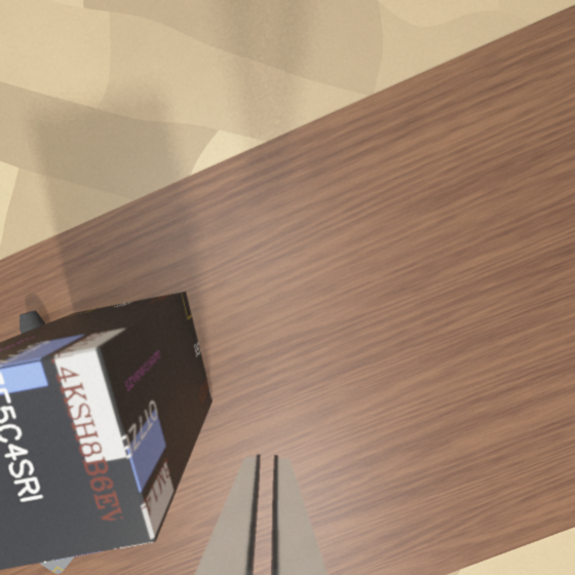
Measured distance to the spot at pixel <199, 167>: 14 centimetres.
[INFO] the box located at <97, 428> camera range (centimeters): 8
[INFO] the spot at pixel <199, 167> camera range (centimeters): 14
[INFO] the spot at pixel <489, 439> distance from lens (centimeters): 16
